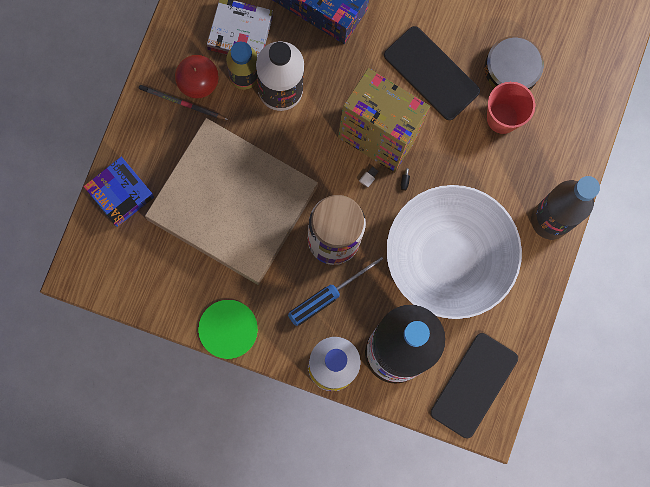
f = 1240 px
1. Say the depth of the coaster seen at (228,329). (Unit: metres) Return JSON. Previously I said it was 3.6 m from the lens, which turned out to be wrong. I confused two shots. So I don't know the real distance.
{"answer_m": 1.79}
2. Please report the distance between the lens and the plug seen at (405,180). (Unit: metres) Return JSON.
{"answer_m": 1.83}
